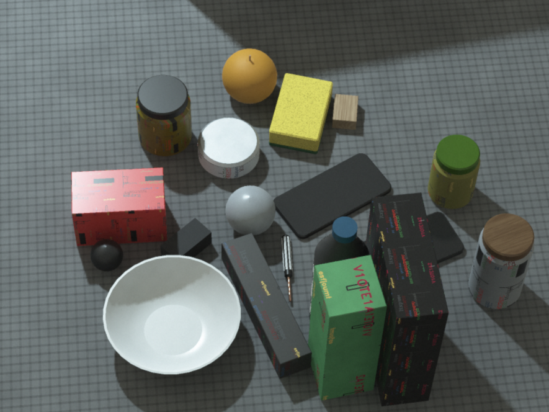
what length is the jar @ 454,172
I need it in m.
0.11
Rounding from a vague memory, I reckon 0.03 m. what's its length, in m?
0.11
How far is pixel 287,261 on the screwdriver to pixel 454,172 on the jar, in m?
0.25
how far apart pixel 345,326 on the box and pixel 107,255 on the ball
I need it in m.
0.38
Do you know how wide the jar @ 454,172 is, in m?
0.06
